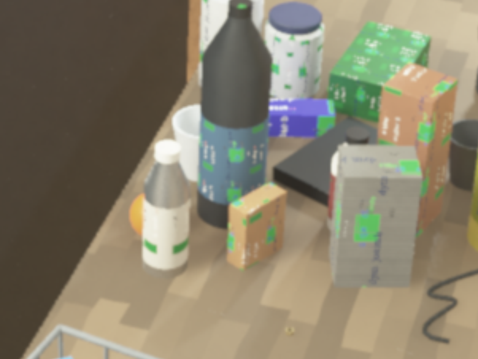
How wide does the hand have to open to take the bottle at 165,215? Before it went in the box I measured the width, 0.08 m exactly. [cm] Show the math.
True size = 8.0 cm, as given
Answer: 8.0 cm
